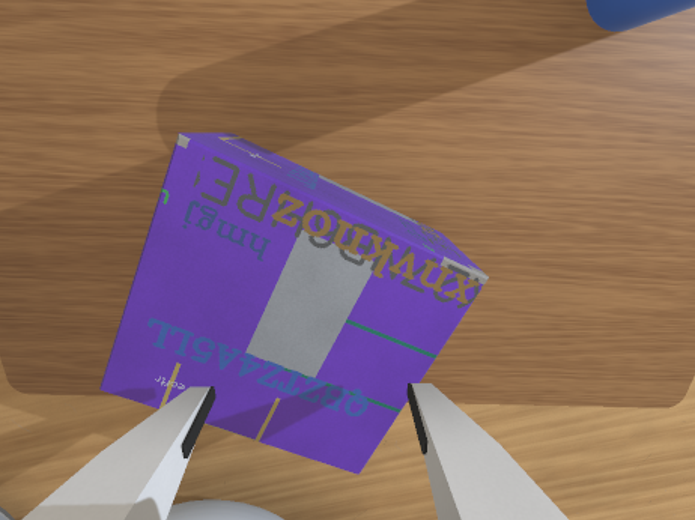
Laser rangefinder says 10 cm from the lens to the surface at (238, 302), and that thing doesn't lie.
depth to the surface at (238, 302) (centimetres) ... 10
